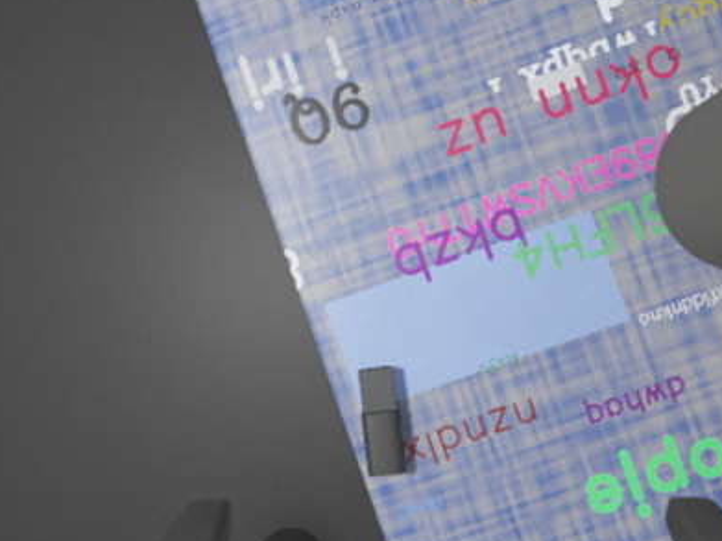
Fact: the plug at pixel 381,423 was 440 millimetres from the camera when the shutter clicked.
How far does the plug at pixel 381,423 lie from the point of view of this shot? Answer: 440 millimetres from the camera.
